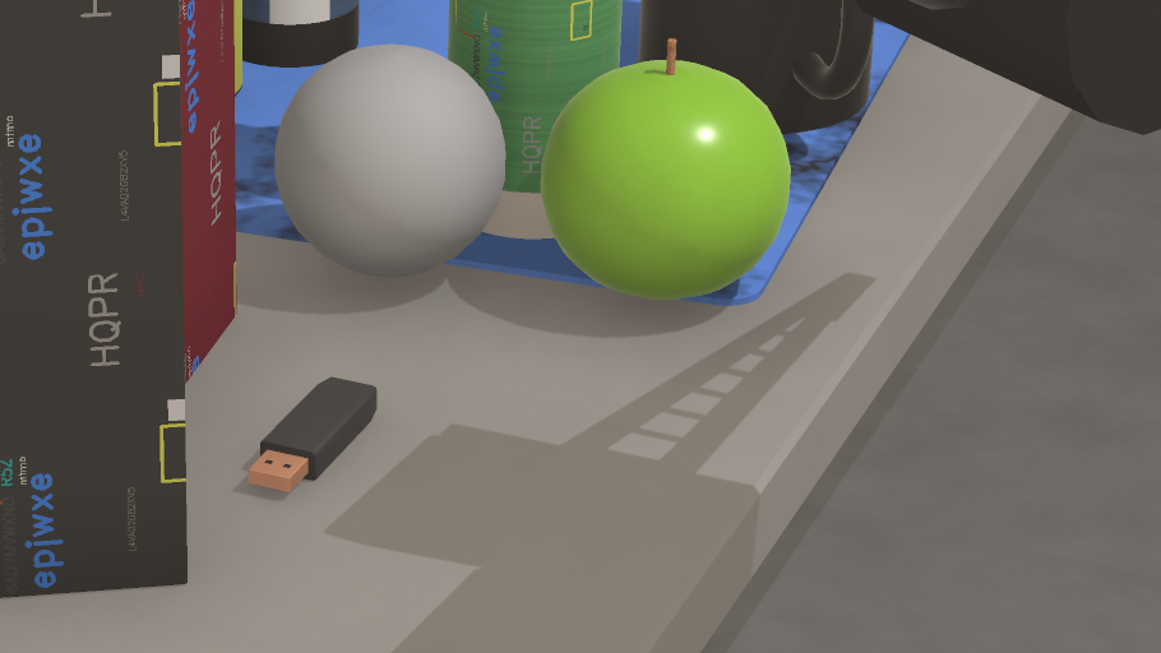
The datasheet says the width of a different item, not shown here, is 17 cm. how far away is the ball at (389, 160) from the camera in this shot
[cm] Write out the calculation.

True size ~ 6.5 cm
Opposite edges: (276, 160), (504, 160)
Size in pixels = 504 - 276 = 228 px
Focal length ~ 3980 px
Distance = focal length * true size / size in pixels = 3980 * 6.5 / 228 = 113.5 cm
